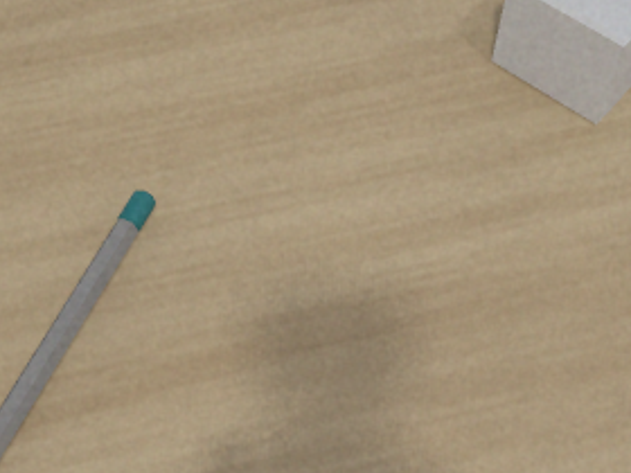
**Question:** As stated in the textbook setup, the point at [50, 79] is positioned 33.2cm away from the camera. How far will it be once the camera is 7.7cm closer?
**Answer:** 25.5cm

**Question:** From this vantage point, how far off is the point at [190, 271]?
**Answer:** 30.1cm

